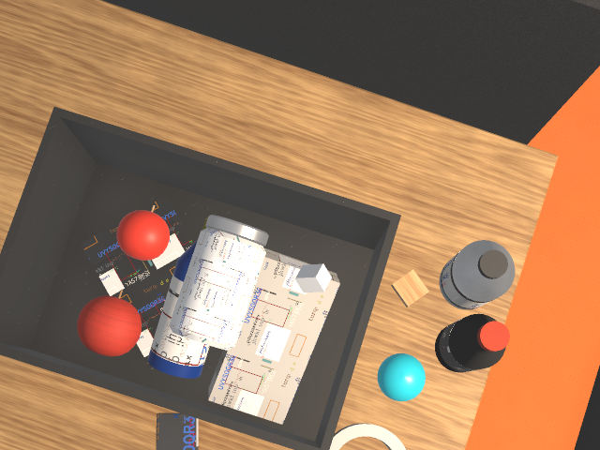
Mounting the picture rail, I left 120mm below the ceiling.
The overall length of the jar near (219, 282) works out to 131mm.
